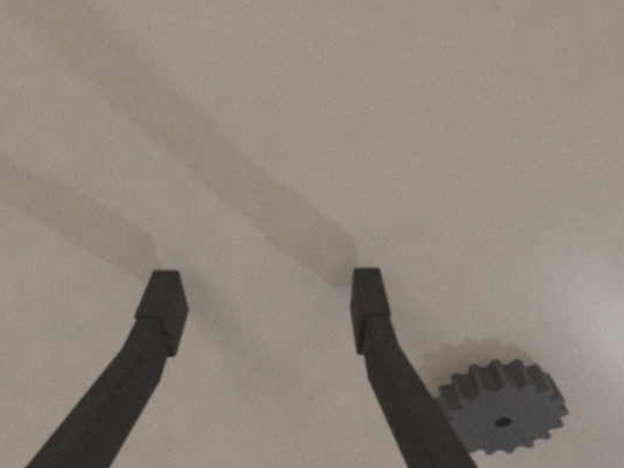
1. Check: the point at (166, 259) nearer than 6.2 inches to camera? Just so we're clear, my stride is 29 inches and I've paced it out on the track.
yes
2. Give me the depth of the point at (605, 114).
4.1 inches
